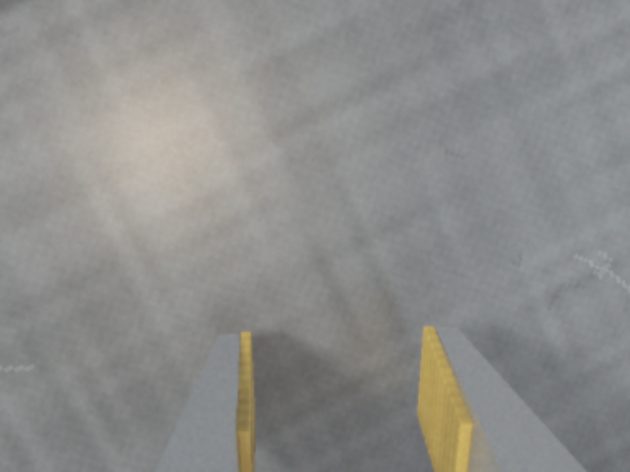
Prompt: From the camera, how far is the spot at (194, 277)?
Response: roughly 11 cm

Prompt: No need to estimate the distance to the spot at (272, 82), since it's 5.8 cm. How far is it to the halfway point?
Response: 2.9 cm

